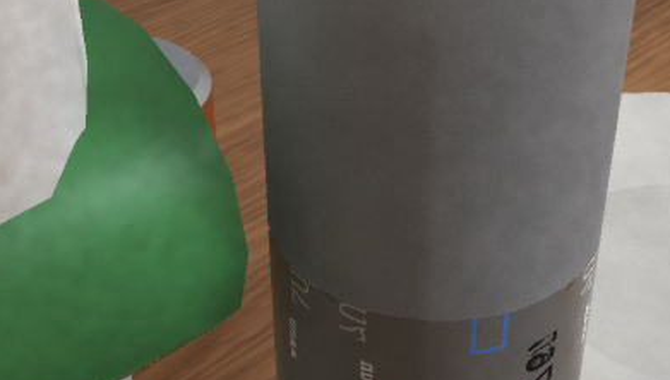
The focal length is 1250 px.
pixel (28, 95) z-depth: 0.249 m
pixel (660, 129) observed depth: 0.615 m
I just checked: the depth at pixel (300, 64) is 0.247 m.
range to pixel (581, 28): 0.235 m
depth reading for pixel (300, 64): 0.247 m
